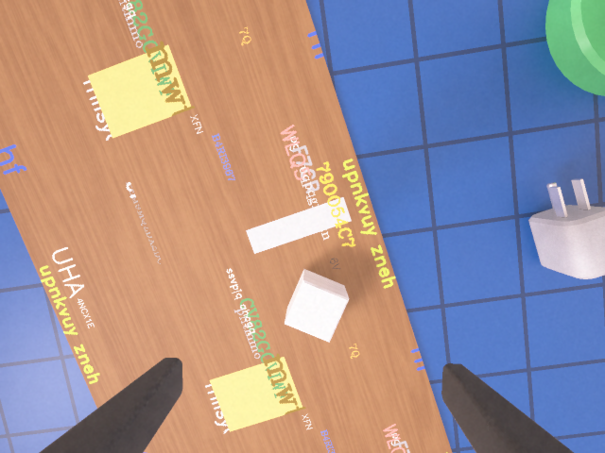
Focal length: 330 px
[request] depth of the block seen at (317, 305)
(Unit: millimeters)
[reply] 189 mm
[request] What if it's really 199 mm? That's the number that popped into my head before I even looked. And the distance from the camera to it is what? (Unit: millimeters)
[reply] 189 mm
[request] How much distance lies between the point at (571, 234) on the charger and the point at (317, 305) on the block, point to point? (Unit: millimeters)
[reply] 141 mm
